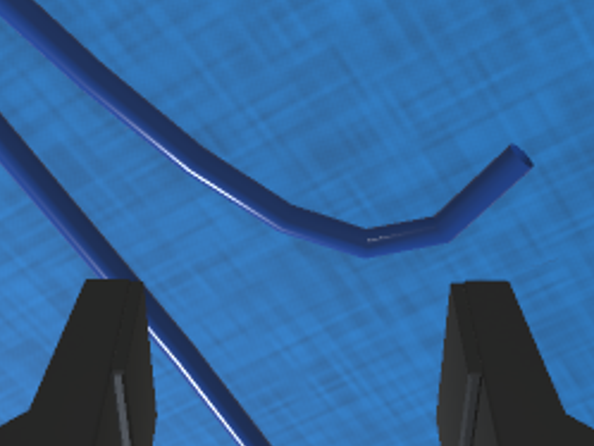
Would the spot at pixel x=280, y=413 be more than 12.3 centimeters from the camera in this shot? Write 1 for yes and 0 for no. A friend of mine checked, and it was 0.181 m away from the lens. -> 1
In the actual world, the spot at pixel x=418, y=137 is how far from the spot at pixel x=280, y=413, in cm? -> 6.1 centimeters.
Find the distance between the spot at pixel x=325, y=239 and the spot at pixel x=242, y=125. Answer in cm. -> 2.2 centimeters.
